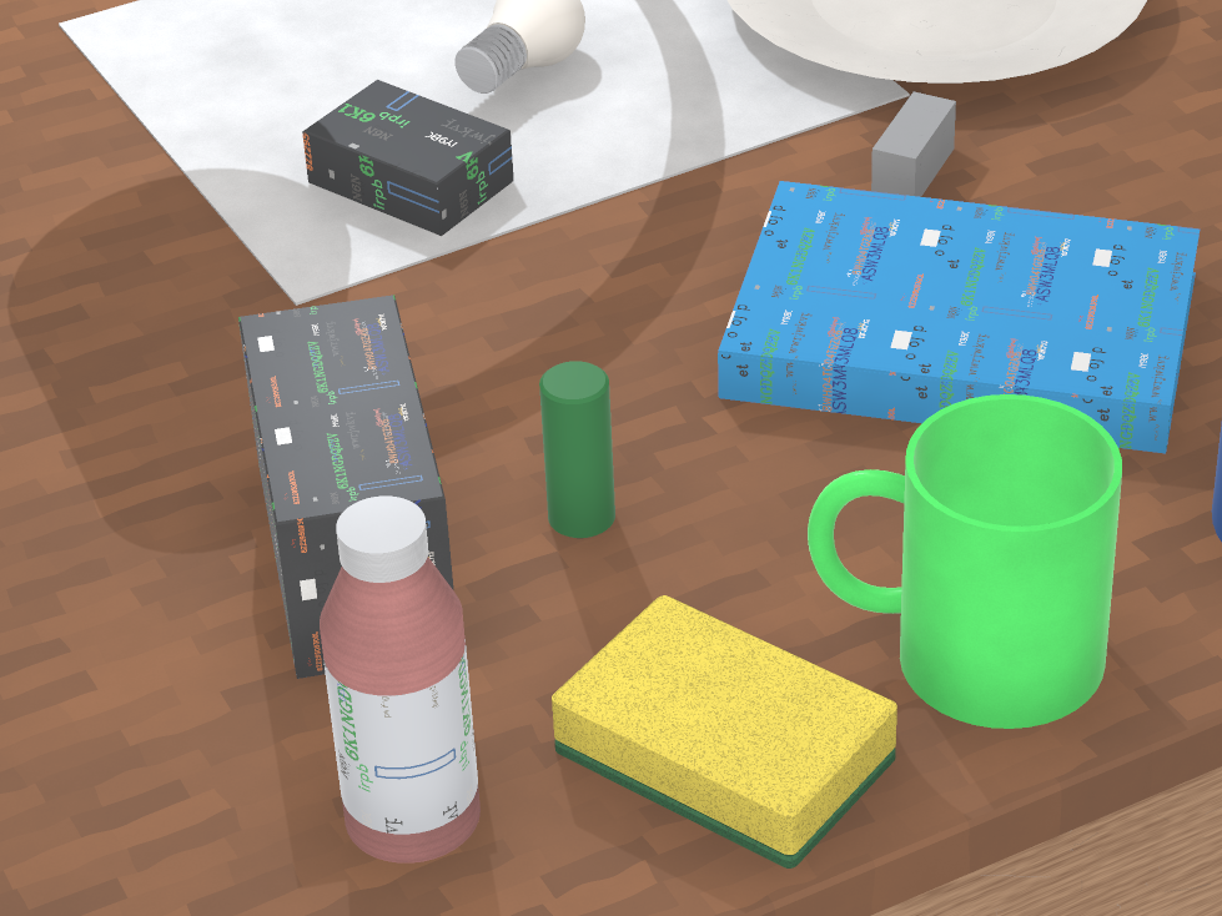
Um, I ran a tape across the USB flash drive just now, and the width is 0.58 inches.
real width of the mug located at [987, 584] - 5 inches
